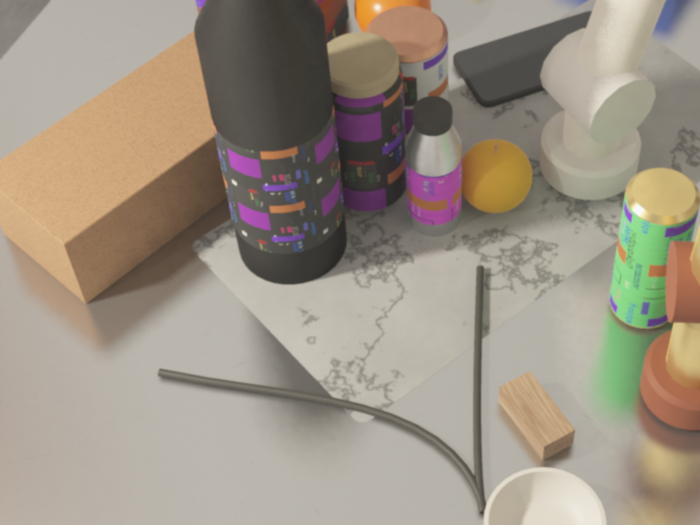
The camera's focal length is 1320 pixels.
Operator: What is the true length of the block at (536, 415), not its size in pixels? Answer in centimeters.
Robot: The true length of the block at (536, 415), not its pixel size, is 6.3 centimeters.
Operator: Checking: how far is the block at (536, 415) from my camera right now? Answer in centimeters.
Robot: Along the camera's viewing axis, the block at (536, 415) is 95.3 centimeters out.
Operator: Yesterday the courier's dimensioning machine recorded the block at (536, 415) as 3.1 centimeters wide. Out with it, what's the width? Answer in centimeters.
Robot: Edge to edge, the block at (536, 415) spans 3.1 centimeters.
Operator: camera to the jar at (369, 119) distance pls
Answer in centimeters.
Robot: The distance from the camera to the jar at (369, 119) is 99.2 centimeters.
